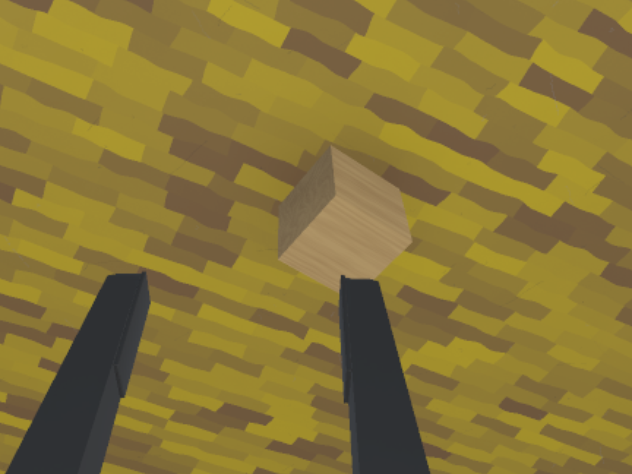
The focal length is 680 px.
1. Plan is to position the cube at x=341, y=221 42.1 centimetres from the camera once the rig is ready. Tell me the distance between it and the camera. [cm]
The cube at x=341, y=221 sits about 24.6 cm away.
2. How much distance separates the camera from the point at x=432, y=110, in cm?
Its depth is about 26 cm.
